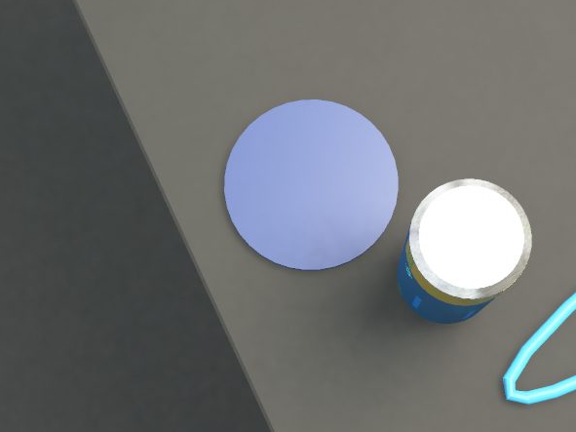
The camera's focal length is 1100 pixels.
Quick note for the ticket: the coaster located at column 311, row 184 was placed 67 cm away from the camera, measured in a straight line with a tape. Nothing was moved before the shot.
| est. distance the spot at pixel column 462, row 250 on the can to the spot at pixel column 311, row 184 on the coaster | 17 cm. |
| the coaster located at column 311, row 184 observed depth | 67 cm. |
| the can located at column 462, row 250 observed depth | 52 cm. |
